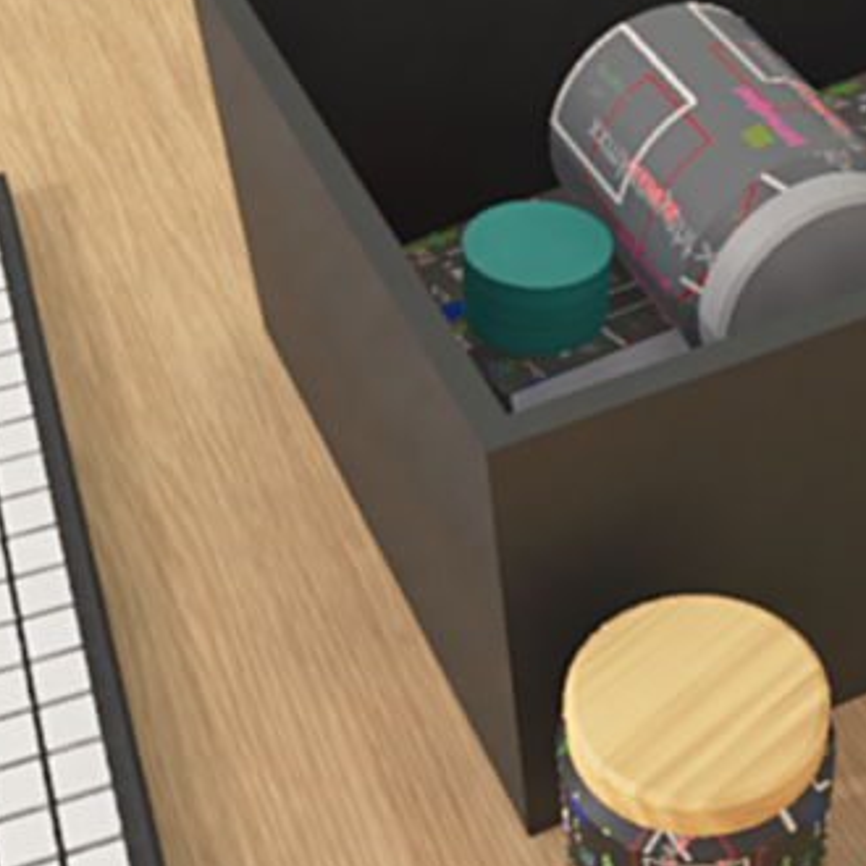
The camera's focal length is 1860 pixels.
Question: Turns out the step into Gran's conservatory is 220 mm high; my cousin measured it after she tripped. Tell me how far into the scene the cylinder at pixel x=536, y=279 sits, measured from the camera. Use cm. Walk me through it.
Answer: True size ≈ 4.2 cm
Endpoints: (463, 279), (607, 279)
Size in the image = 607 − 463 = 144 px
Distance from the camera = focal length × true size / size in the image = 1860 × 4.2 / 144 = 54.2 cm
